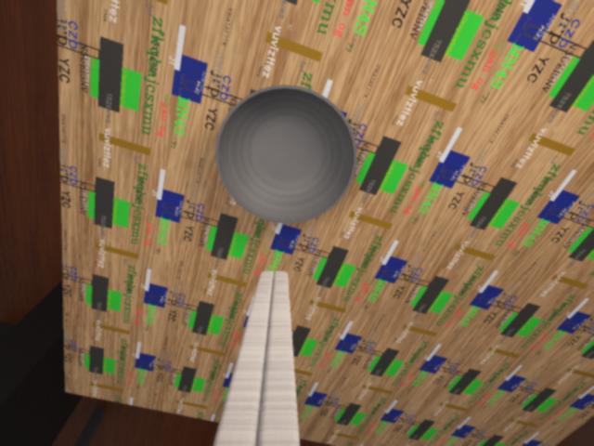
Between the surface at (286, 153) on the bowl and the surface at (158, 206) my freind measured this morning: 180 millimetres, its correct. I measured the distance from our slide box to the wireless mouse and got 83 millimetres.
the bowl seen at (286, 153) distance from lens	370 millimetres
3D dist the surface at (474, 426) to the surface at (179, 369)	578 millimetres
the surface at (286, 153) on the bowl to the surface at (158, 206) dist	180 millimetres
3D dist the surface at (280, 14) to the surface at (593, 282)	547 millimetres
